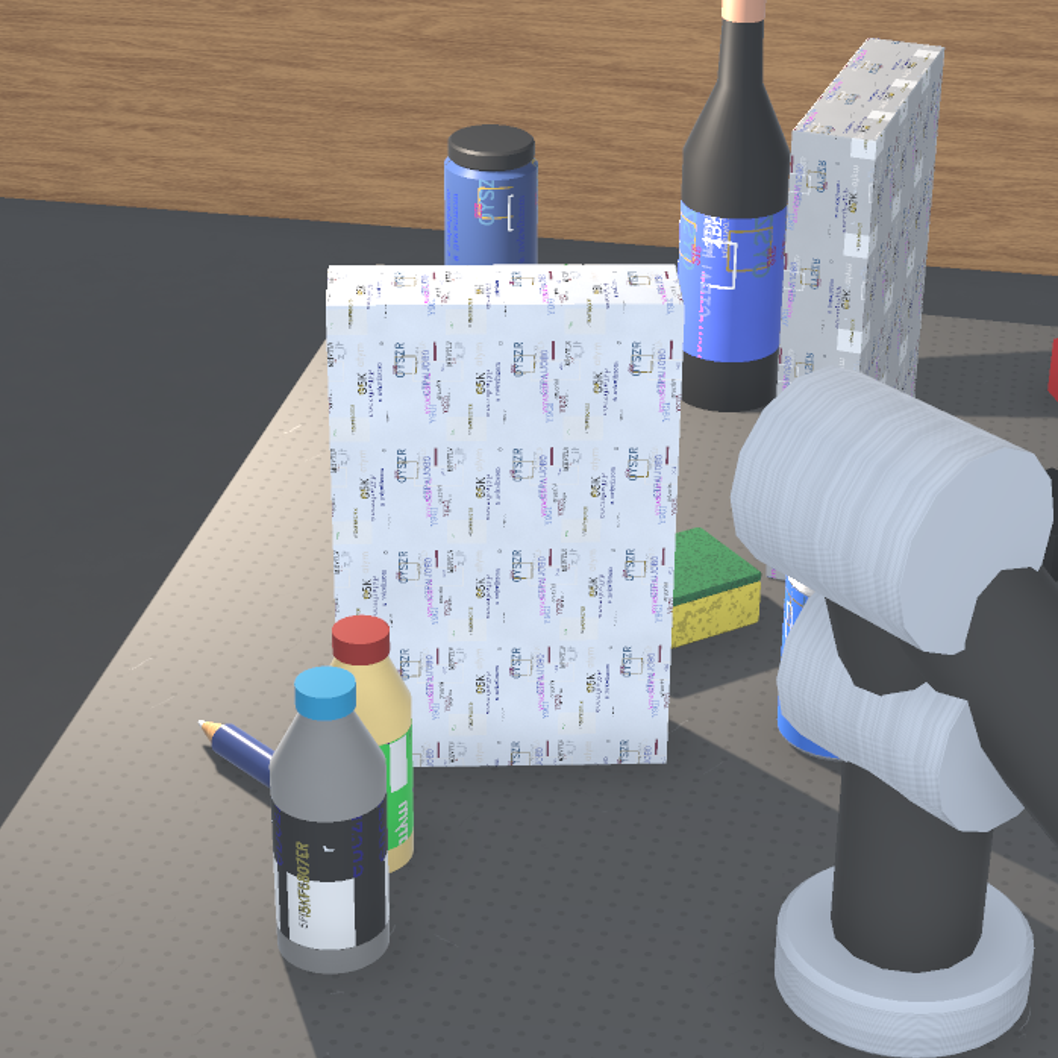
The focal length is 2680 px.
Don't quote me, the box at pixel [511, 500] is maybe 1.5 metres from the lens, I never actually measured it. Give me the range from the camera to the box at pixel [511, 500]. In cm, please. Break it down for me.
Physical size ≈ 18.6 cm
Endpoints: (332, 516), (674, 514)
Apparent size = sqrt((674 - 332)^2 + (516 - 514)^2) = 342 px
Distance = focal length * physical size / apparent size = 2680 * 18.6 / 342 = 145.8 cm
